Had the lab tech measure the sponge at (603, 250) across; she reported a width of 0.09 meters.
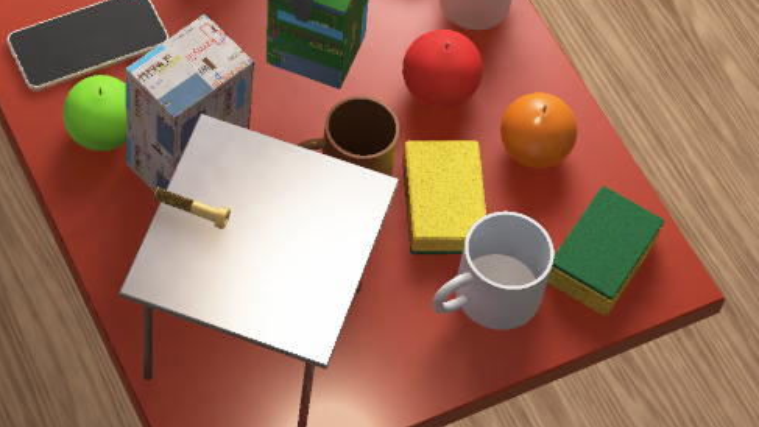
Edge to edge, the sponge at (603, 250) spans 0.09 meters.
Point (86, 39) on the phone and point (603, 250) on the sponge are 0.73 meters apart.
